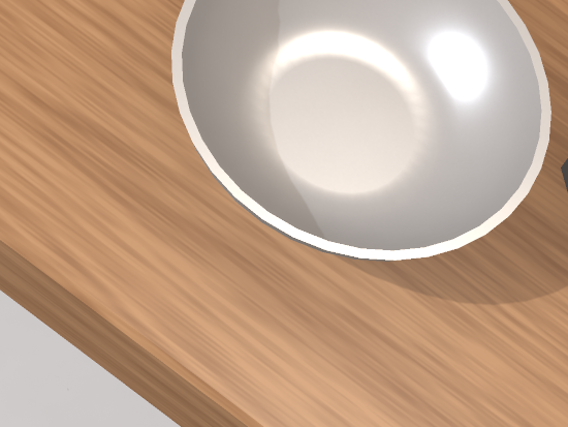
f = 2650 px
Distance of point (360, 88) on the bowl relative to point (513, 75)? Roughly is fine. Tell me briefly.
It comes to 5 cm.
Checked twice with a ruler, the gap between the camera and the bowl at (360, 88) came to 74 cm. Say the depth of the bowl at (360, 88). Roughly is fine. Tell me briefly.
That's given as 74 cm.
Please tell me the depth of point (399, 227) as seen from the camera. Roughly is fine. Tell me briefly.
The depth is 72 cm.
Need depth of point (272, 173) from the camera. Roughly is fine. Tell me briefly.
72 cm from the camera.
